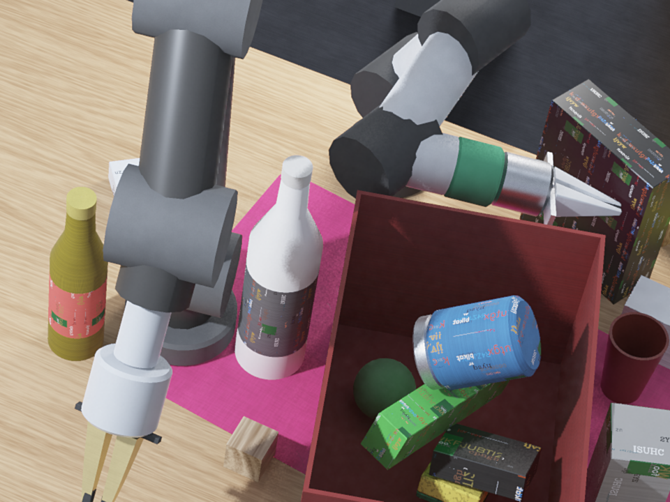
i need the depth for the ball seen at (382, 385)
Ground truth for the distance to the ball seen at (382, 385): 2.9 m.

I'll go with the given 2.9 m.

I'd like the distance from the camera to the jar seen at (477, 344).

It's 2.7 m away.

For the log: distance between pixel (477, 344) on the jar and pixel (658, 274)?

0.6 m

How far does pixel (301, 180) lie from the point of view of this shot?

2.7 m from the camera.

